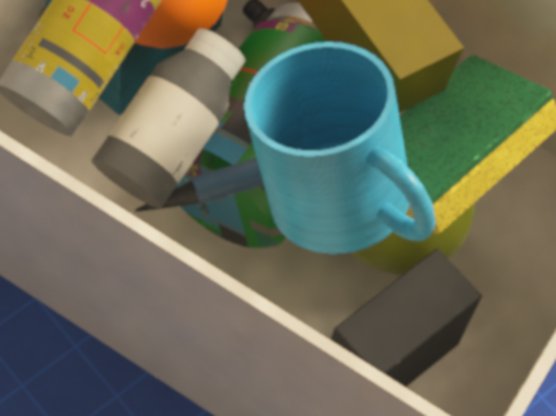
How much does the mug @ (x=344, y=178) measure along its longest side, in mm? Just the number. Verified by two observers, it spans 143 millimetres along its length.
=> 143
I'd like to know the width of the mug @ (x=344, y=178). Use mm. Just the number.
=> 95
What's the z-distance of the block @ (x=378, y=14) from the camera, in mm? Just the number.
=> 1233
